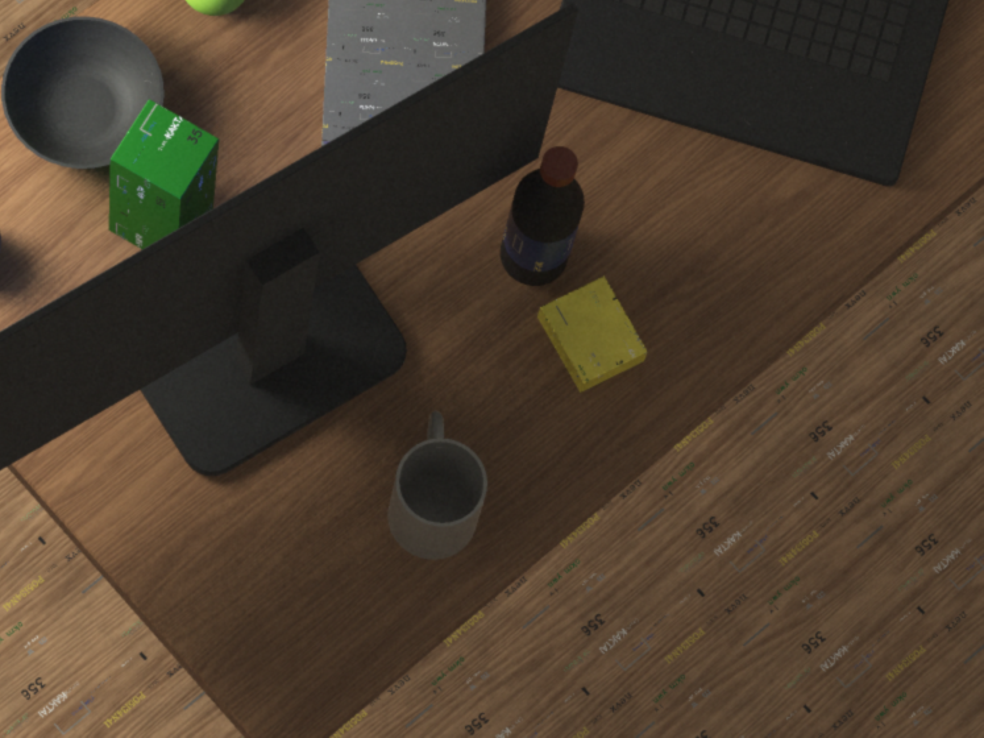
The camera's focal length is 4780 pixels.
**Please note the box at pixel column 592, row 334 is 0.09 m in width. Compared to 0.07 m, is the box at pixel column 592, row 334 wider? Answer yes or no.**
yes

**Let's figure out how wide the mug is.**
approx. 0.1 m

